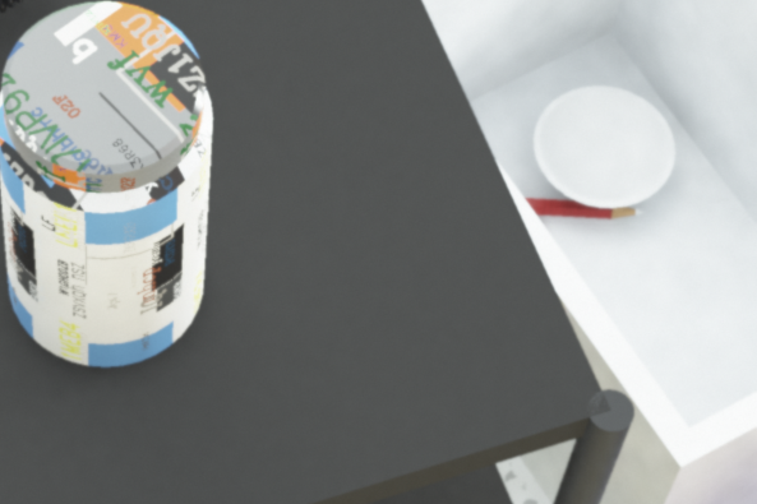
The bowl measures 8 centimetres across.
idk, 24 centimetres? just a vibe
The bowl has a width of 8 centimetres.
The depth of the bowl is 147 centimetres.
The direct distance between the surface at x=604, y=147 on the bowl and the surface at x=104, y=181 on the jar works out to 74 centimetres.
